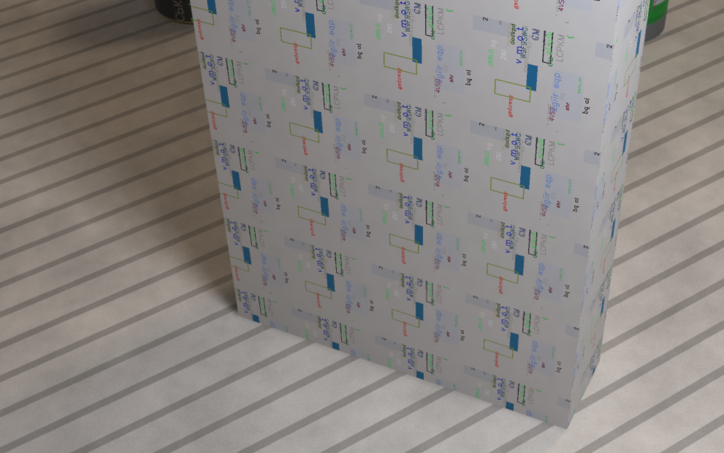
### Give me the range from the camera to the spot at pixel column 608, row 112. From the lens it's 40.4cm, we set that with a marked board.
40.4cm

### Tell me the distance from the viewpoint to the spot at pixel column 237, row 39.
45.7cm

